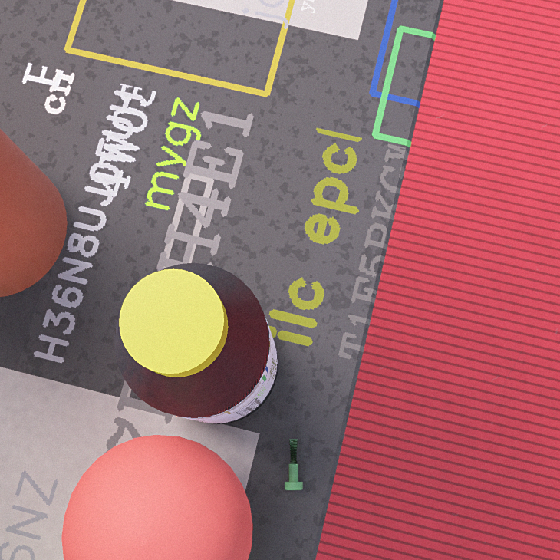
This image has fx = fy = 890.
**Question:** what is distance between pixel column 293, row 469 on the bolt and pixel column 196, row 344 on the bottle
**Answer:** 14.1 centimeters.

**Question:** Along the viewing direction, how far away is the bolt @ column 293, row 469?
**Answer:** 37.7 centimeters.

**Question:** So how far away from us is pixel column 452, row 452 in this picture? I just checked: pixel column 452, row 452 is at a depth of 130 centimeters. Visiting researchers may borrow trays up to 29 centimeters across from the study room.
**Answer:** 130 centimeters.

